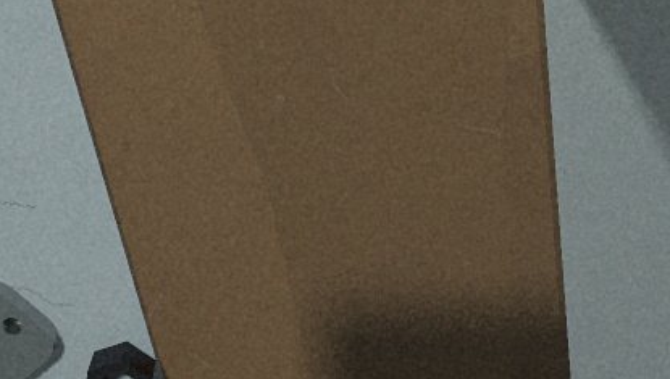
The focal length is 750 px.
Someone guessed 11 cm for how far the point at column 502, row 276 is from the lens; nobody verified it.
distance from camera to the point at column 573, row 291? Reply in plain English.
About 94.8 cm from the camera.

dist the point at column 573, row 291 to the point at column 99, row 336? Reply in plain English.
roughly 86.7 cm

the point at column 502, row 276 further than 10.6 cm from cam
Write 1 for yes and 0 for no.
1

